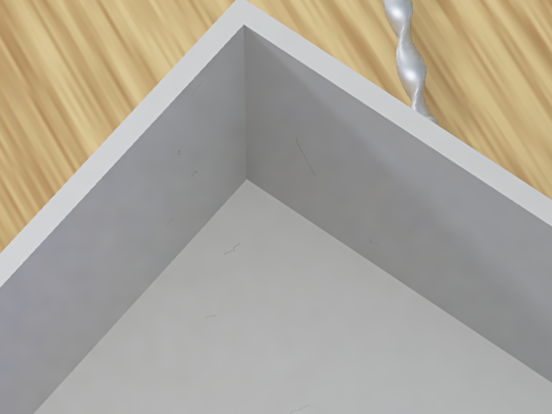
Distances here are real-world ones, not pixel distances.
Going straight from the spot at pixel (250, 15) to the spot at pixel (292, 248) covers 0.08 meters.
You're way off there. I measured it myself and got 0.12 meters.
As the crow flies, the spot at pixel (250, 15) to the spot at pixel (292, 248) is 0.12 meters.
